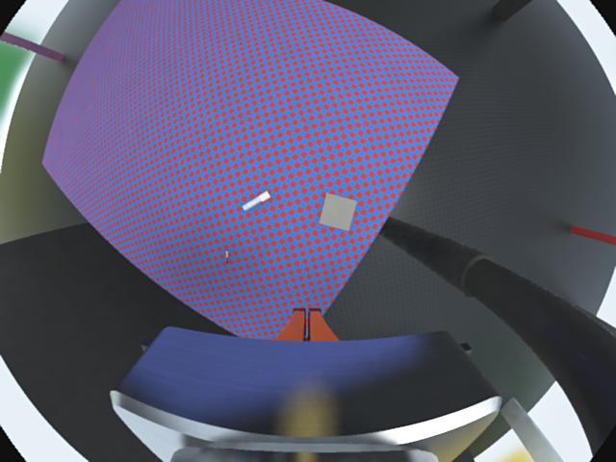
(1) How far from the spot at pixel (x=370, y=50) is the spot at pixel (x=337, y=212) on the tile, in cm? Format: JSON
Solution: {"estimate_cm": 28.4}
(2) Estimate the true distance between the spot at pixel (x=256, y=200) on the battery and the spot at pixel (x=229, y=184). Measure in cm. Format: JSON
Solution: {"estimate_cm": 5.4}
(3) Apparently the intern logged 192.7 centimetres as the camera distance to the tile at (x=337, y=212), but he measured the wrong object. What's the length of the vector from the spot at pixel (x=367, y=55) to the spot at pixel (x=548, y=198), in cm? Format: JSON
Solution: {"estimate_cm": 167.6}
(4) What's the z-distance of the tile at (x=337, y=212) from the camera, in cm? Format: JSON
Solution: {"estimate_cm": 32.9}
